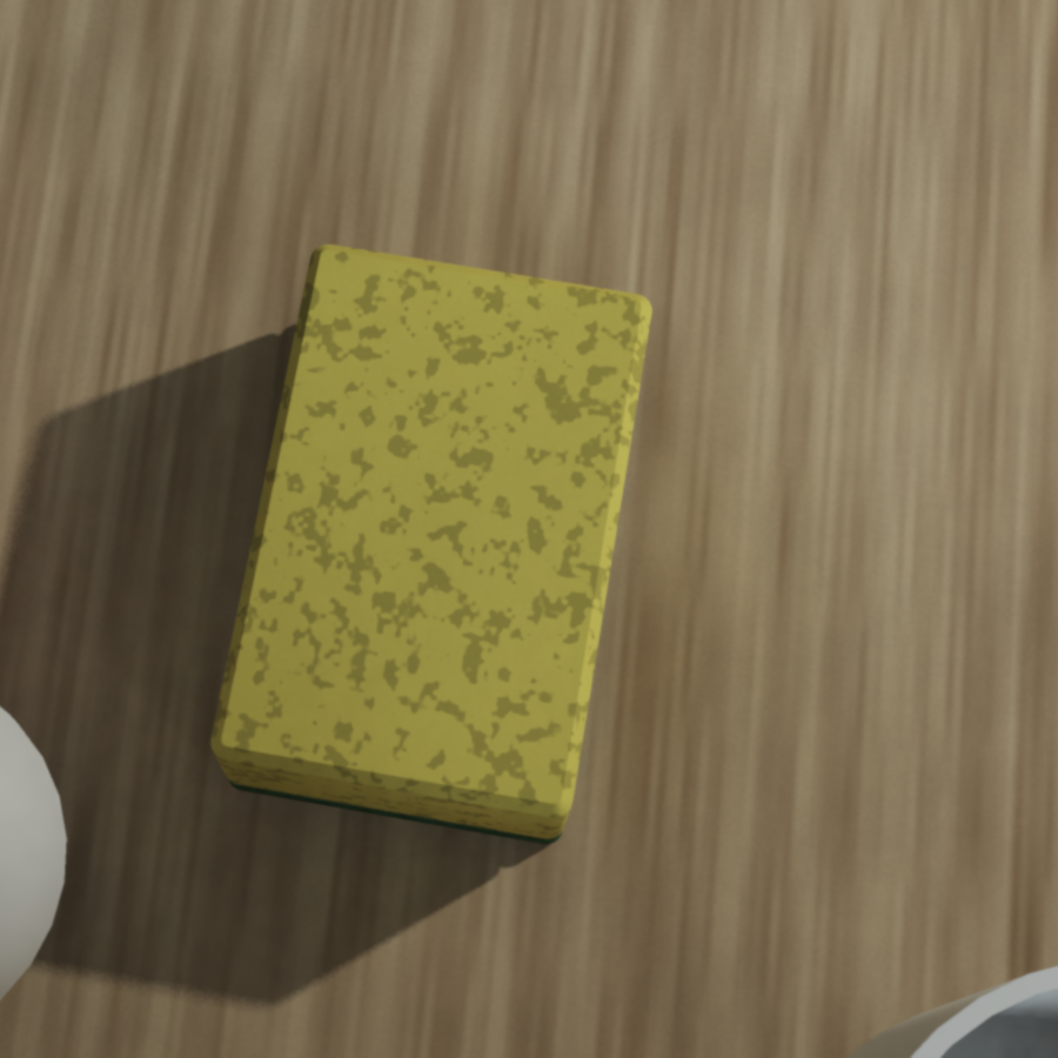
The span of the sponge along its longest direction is 10 centimeters.
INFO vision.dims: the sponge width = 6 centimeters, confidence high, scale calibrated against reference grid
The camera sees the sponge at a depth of 39 centimeters.
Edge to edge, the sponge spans 6 centimeters.
